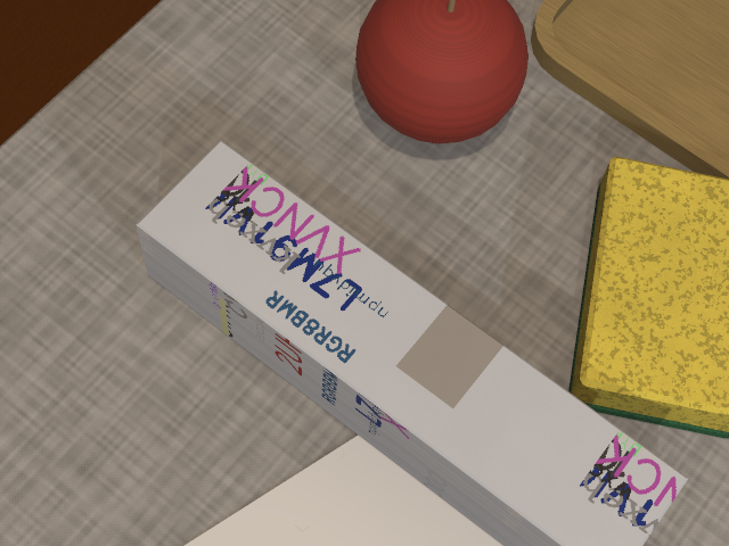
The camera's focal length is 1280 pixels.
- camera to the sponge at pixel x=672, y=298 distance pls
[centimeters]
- 47.4 cm
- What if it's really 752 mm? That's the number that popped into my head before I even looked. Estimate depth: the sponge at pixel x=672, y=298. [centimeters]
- 47.4 cm
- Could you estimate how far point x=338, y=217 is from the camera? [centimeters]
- 51.1 cm
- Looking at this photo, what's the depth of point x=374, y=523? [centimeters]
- 45.8 cm
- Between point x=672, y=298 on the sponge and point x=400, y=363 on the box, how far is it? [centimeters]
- 11.1 cm
